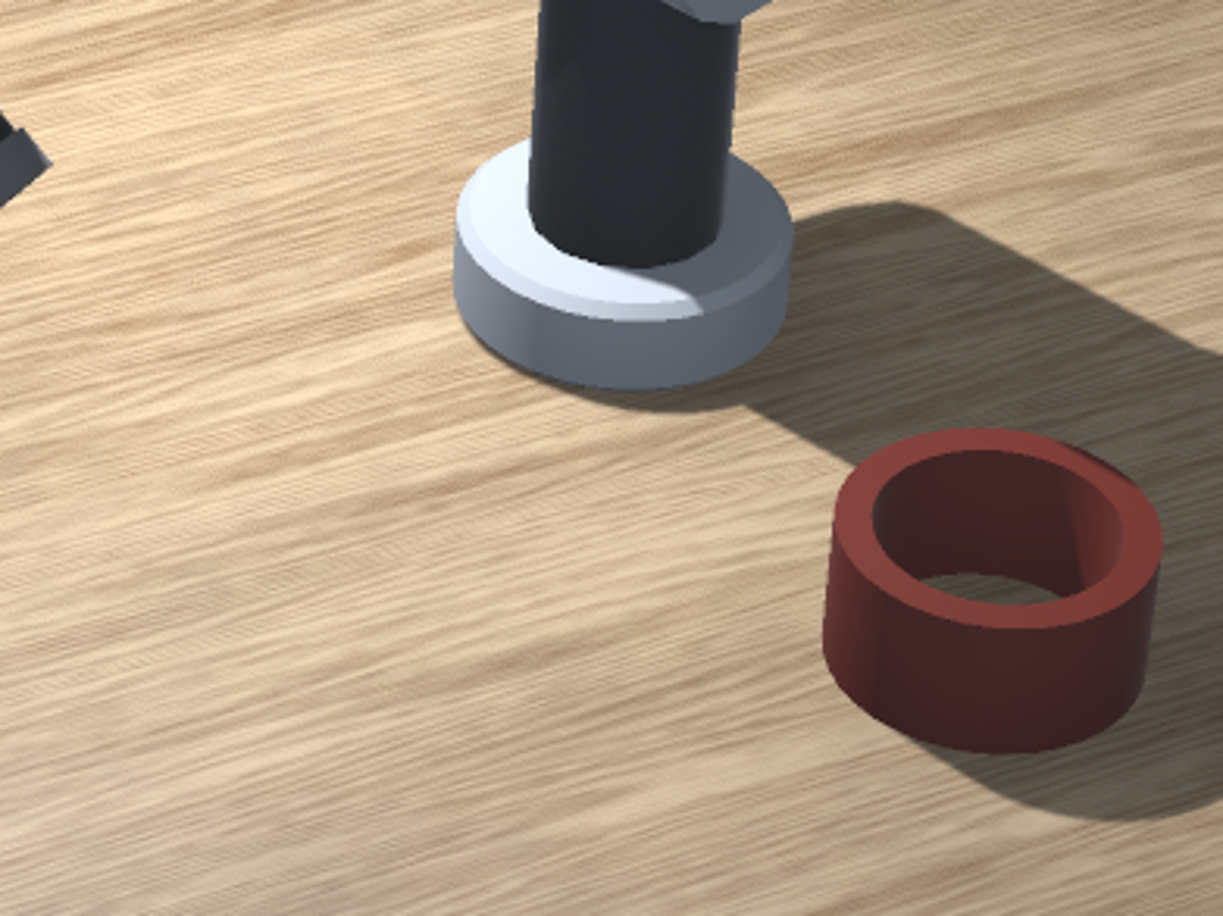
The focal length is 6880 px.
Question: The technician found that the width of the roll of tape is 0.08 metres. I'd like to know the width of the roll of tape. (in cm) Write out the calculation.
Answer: Physical size ≈ 8.0 cm (as stated)
No estimate is needed, so the answer is 8.0 cm.
